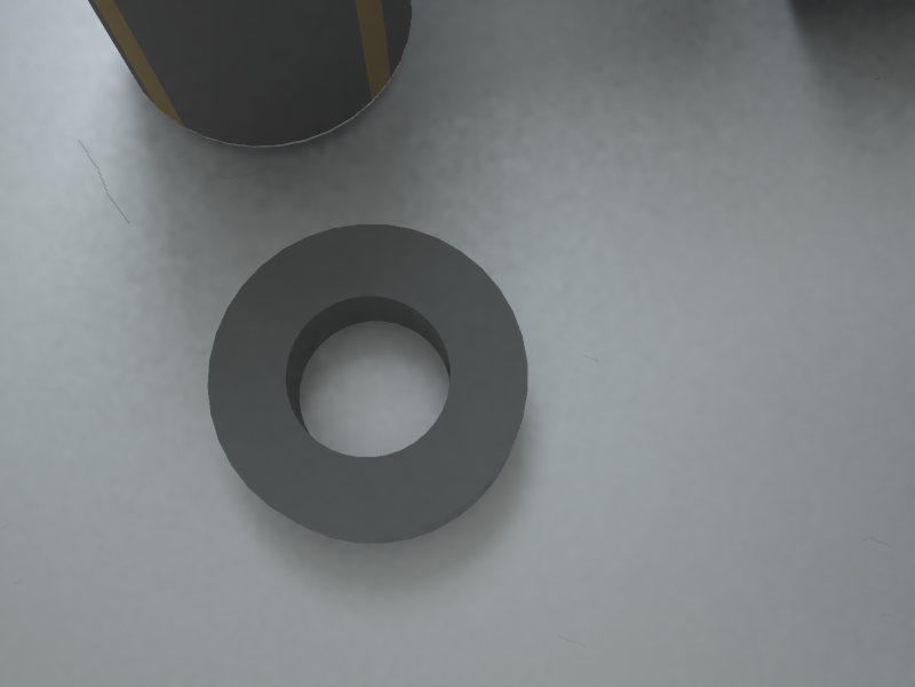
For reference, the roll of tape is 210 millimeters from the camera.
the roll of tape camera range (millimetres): 210
